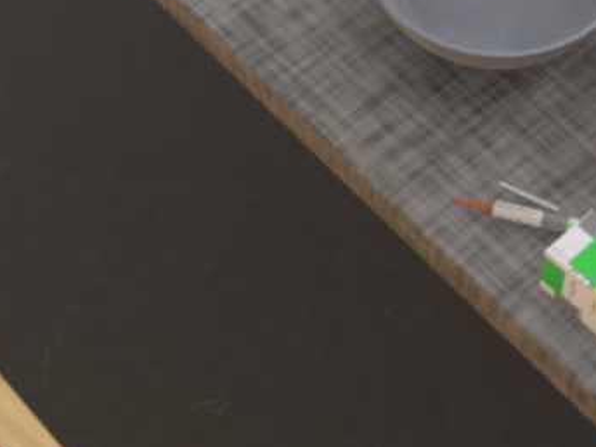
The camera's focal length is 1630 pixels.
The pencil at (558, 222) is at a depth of 37.4 inches.
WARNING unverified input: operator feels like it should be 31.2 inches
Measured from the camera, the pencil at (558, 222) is 37.4 inches away.
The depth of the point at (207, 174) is 67.4 inches.
